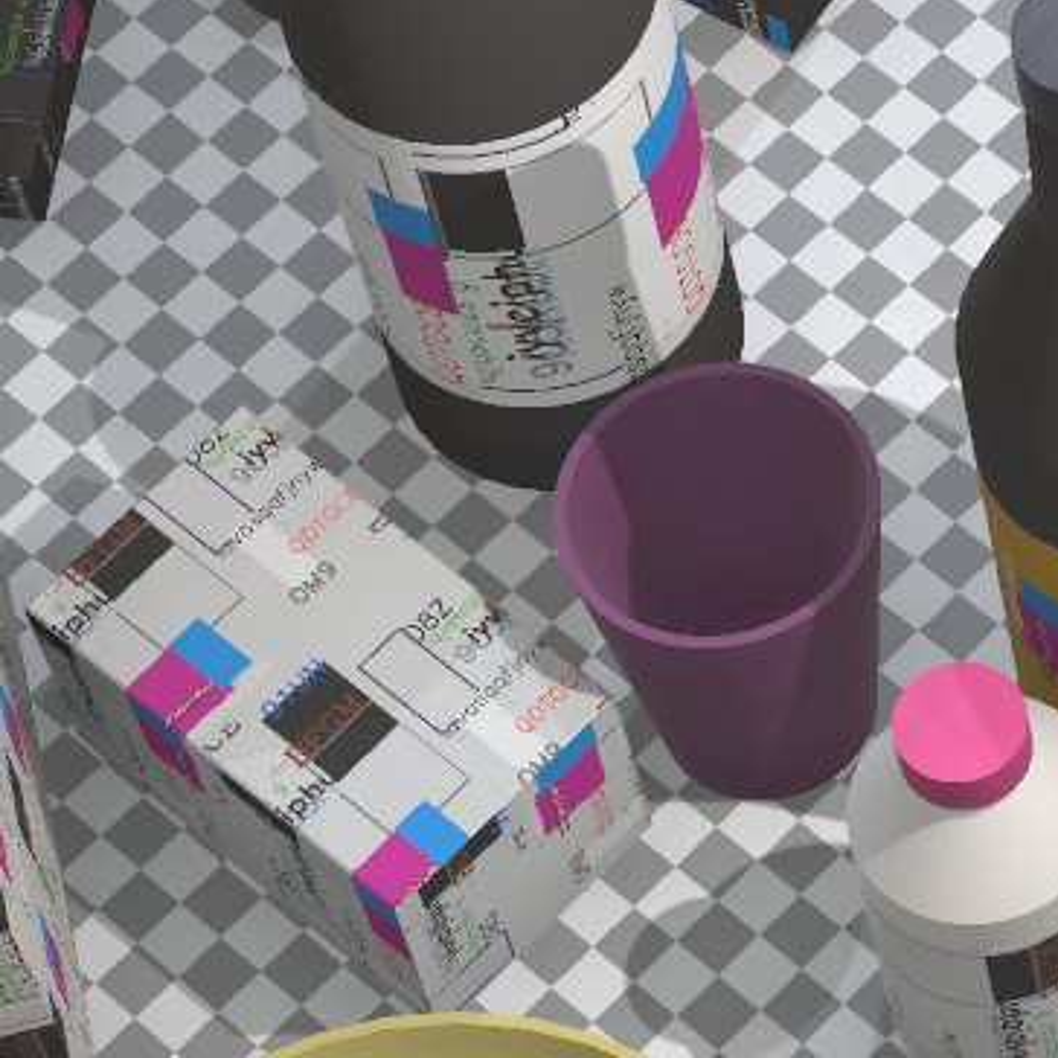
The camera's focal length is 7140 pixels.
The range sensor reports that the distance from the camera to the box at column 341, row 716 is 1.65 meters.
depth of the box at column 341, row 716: 1.65 meters
